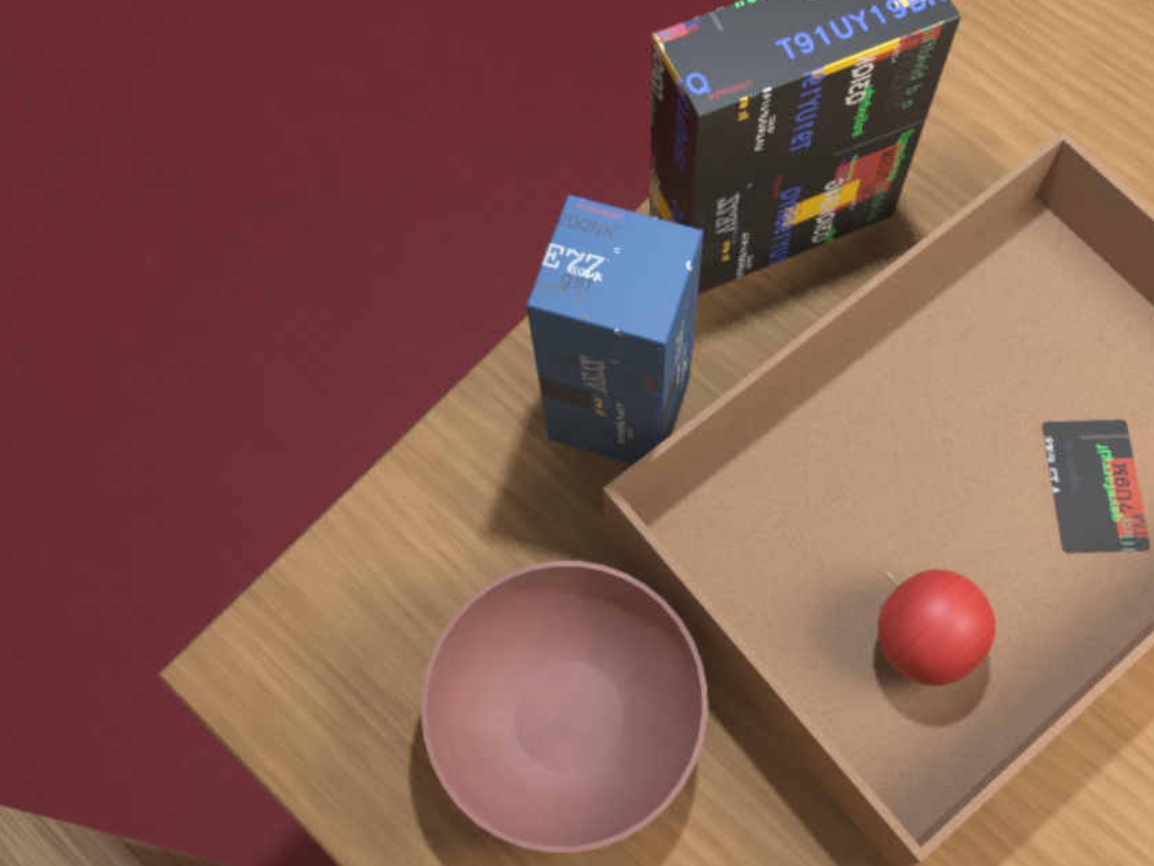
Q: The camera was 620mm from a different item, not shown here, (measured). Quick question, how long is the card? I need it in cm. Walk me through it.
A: Distance ~ 87.2 cm
Opposite edges: (1085, 421), (1106, 552)
Size in pixels = sqrt((1106 - 1085)**2 + (552 - 421)**2) = 133 px
Focal length ~ 1390 px
Real size = distance * size in pixels / focal length = 87.2 * 133 / 1390 = 8.3 cm
